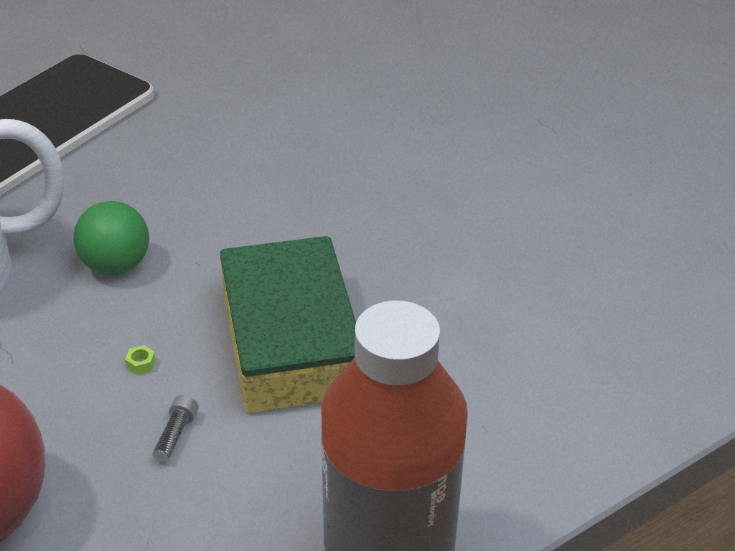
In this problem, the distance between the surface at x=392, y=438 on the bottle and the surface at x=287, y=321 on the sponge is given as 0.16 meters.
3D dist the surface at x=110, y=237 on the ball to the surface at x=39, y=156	0.05 meters.
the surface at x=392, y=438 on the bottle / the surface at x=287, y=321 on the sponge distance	0.16 meters.
